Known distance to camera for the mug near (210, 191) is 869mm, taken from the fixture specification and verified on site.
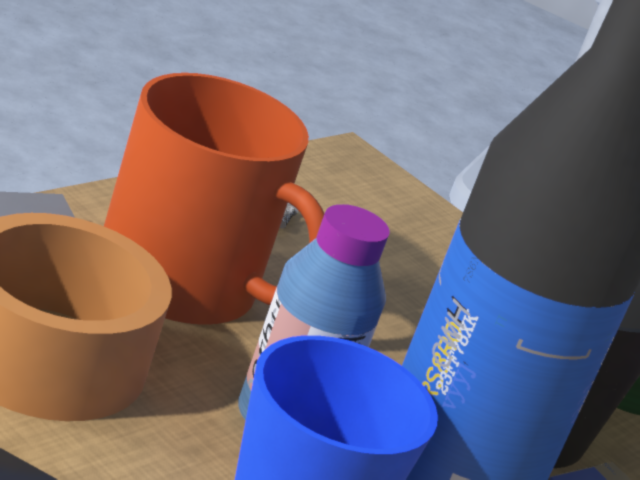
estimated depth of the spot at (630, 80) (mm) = 684
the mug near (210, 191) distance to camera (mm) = 869
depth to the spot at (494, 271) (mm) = 713
